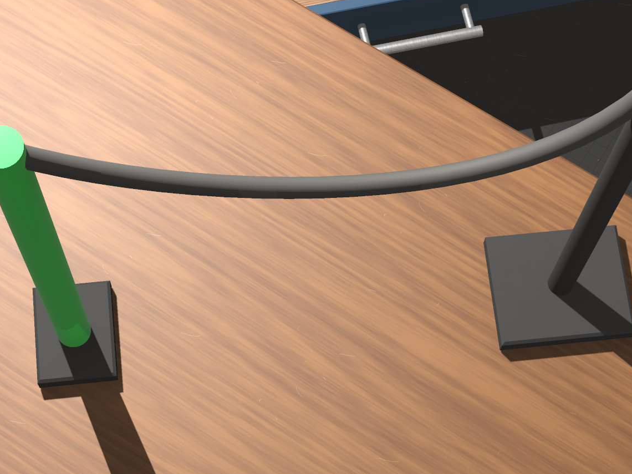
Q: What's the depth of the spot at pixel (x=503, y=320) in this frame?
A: approx. 43.3 in
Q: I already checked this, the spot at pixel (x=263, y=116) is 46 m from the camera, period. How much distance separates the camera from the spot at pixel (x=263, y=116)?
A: It looks closer to 45.8 in, so I'd double-check that 46 m.
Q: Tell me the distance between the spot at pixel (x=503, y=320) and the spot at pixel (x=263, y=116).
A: approx. 8.8 in
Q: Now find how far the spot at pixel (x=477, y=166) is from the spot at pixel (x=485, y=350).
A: approx. 9.8 in
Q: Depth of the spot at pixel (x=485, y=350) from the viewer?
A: approx. 43.6 in
